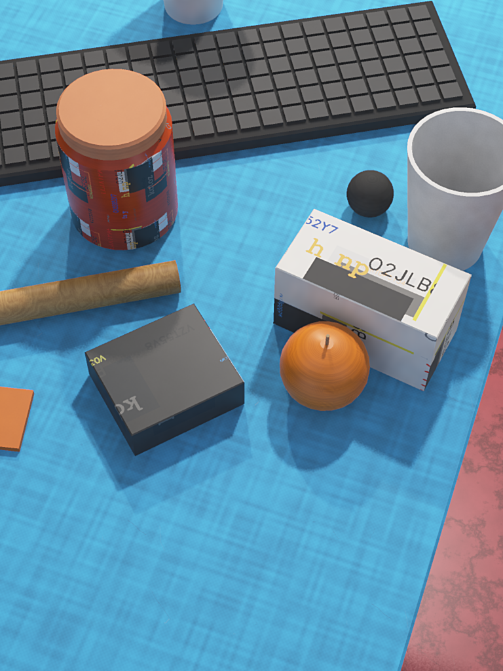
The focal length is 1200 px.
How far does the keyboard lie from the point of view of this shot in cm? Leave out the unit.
100
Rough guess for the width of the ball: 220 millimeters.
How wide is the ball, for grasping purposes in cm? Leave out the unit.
3.6
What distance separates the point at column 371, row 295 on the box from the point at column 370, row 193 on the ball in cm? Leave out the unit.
12.7
